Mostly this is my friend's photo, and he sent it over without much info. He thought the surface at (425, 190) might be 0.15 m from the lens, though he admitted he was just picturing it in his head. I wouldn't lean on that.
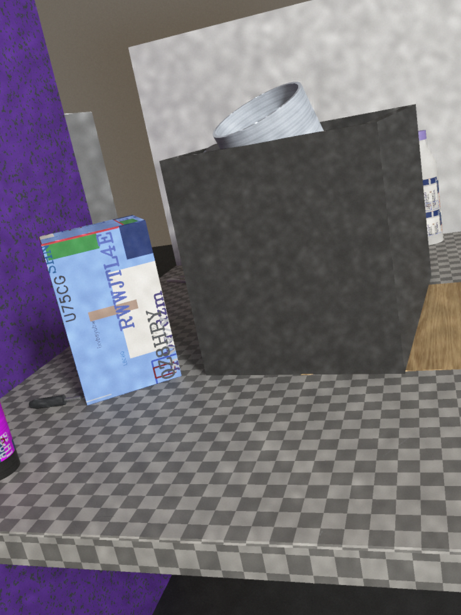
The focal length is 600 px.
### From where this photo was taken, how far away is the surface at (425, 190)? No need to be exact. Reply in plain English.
0.93 m.

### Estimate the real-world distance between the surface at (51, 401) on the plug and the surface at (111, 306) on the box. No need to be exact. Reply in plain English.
roughly 0.12 m

